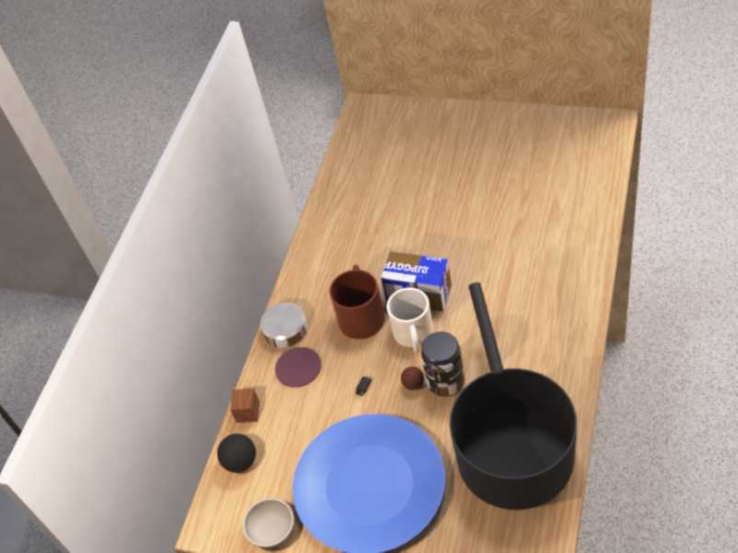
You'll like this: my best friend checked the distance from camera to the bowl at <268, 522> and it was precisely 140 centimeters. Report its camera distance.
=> 140 centimeters
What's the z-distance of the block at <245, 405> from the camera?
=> roughly 148 centimeters
